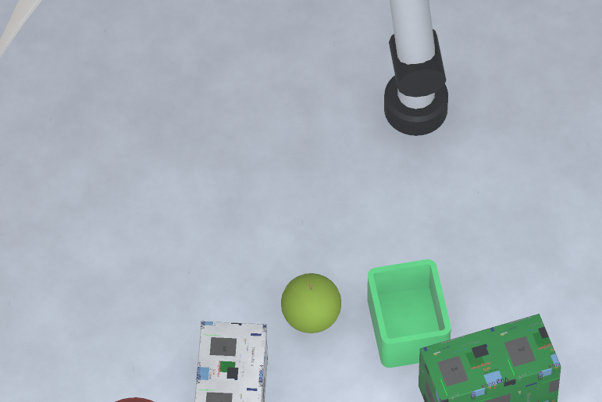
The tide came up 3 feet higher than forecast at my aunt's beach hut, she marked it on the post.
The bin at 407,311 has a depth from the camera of 12.7 feet.
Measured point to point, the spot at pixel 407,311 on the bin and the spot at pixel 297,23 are 1.2 feet apart.
